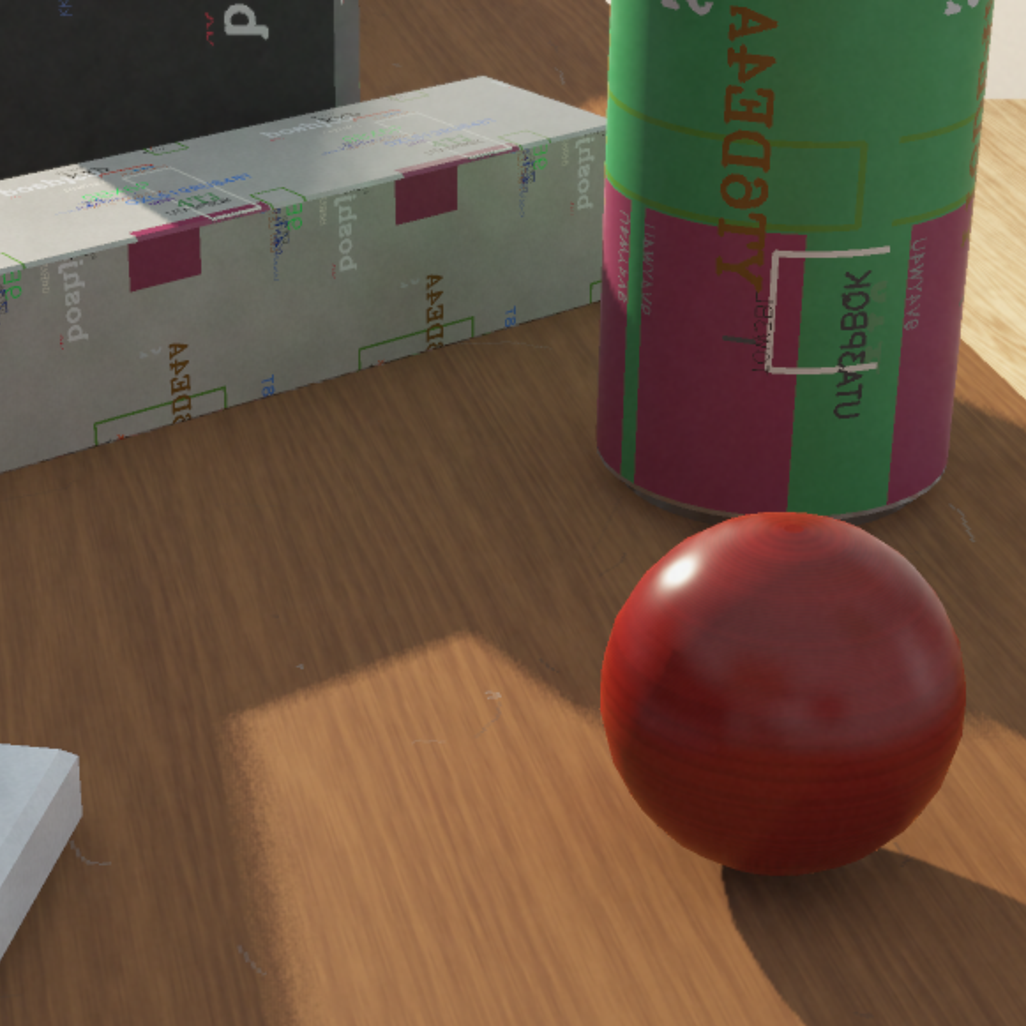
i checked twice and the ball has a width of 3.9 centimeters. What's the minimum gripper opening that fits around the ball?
3.9 centimeters.
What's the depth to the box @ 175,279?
About 40 centimeters.
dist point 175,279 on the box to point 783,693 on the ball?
About 16 centimeters.
